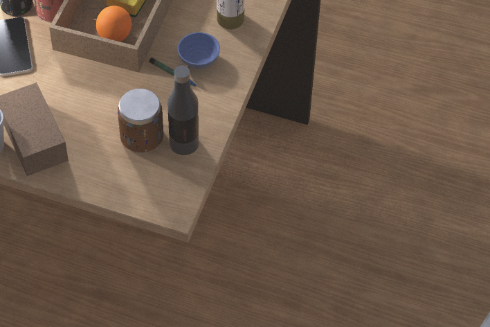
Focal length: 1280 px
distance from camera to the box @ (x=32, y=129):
2.56 metres
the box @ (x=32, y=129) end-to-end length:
0.18 metres
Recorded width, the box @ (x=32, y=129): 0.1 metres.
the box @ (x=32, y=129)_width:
0.1 metres
